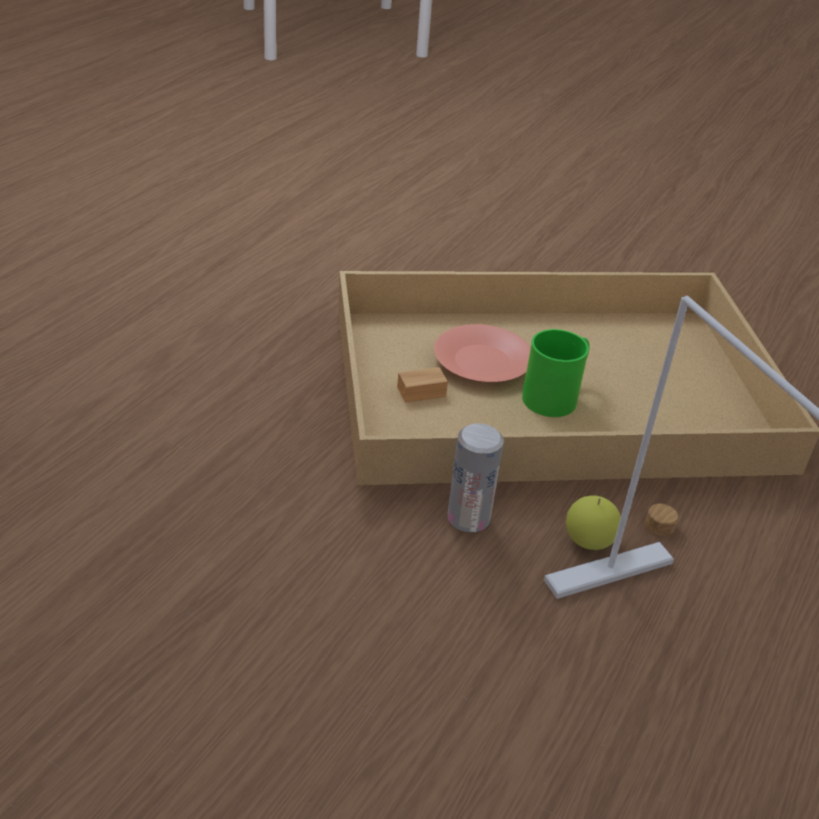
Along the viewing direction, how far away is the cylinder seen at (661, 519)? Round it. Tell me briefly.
The depth is 49 in.
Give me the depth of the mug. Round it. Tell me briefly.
Roughly 55 in.
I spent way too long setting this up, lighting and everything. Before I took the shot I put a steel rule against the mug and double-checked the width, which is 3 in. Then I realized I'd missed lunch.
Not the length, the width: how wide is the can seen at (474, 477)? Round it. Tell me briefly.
2 in
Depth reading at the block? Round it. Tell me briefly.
It's 56 in away.
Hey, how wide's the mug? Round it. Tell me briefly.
The answer is 3 in.
